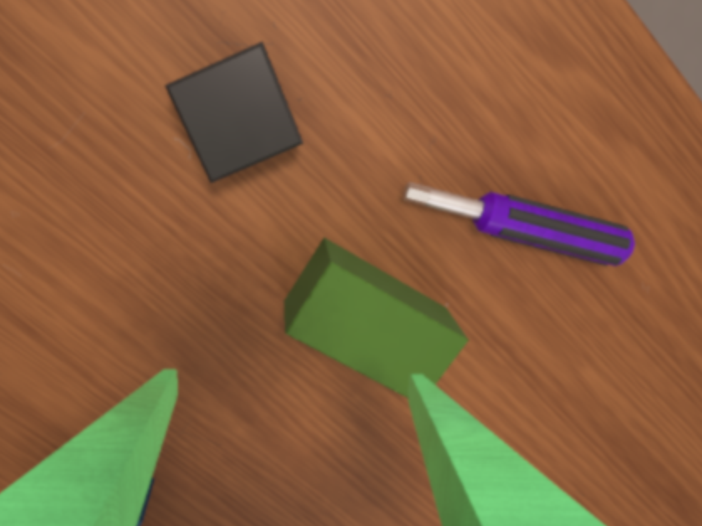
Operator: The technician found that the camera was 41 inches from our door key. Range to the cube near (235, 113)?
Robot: 8.9 inches
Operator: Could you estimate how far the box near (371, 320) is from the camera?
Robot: 10.2 inches
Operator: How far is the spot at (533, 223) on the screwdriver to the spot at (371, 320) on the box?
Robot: 3.2 inches
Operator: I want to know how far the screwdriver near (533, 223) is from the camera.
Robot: 10.8 inches
